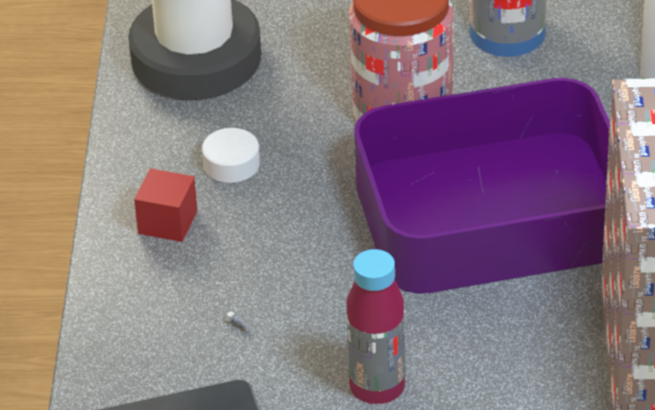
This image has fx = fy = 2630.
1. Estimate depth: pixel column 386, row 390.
2.01 m.
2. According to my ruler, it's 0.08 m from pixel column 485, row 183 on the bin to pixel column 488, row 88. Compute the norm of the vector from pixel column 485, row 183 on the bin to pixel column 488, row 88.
0.08 m.
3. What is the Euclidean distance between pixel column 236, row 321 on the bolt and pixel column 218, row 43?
0.31 m.
